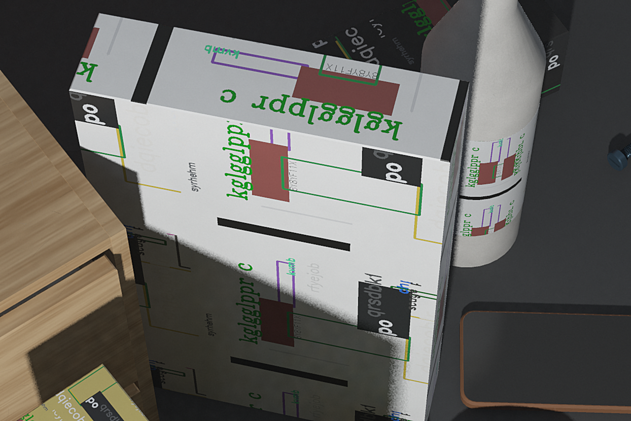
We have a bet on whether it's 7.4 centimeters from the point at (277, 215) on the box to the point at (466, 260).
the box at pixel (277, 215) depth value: 98 centimeters
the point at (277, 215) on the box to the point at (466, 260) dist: 28.5 centimeters
